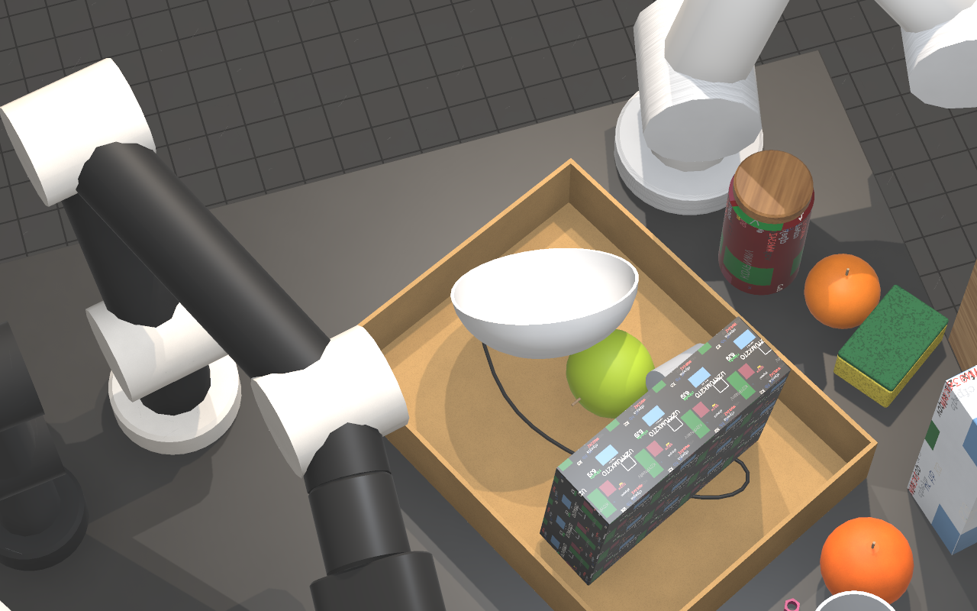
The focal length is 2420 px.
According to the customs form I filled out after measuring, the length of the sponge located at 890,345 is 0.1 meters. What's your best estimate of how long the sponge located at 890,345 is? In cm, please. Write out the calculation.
Actual size = 10.0 cm (as stated)
There's nothing to calculate: the length is 10.0 cm.
